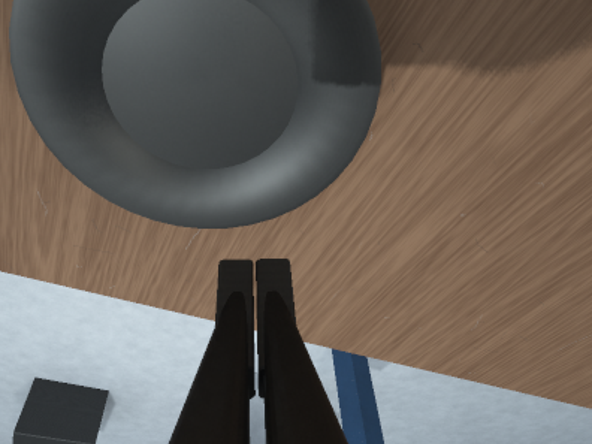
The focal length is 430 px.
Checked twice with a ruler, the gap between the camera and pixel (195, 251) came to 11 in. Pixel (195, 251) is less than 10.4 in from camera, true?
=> No.
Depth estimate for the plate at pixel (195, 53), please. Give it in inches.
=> 7.3 in.
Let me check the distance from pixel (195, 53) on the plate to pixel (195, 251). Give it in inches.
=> 5.3 in.
